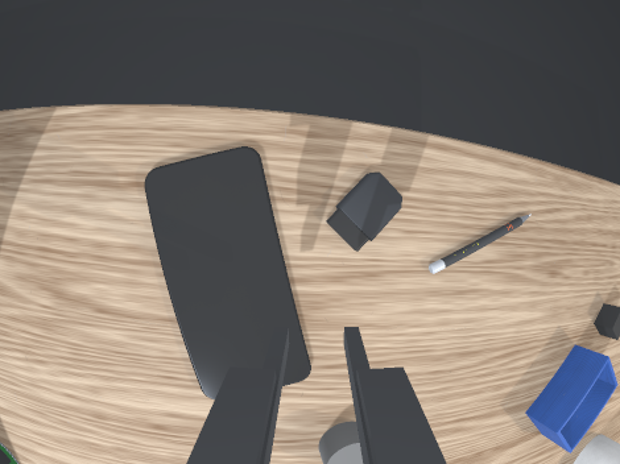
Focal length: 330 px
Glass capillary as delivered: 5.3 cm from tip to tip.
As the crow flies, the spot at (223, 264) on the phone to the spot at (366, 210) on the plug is 9.6 cm.
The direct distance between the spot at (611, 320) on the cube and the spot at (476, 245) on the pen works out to 22.4 cm.
